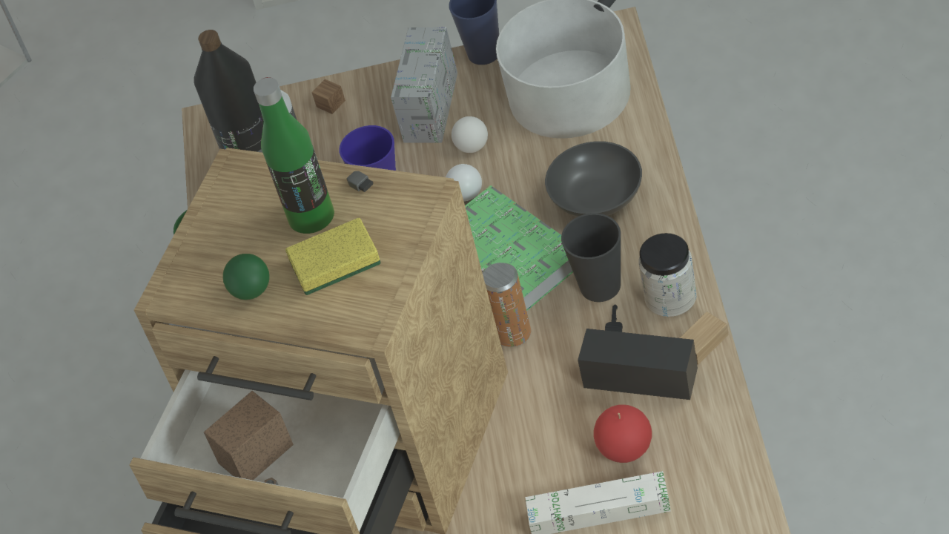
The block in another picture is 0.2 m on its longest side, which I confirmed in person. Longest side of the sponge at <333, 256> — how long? around 0.1 m
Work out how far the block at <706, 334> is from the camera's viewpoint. around 2.72 m
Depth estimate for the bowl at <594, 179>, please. around 2.98 m
